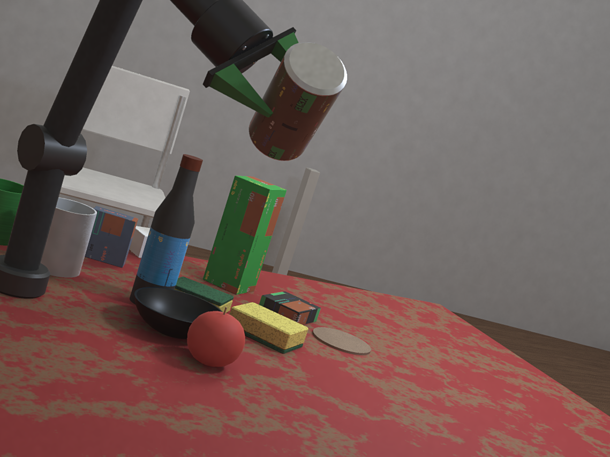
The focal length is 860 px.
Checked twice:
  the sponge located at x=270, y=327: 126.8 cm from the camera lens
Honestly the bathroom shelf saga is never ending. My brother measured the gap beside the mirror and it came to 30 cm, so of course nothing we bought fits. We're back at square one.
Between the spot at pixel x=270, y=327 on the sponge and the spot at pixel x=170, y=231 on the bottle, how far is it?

About 20.3 cm

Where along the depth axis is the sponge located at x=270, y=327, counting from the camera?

126.8 cm

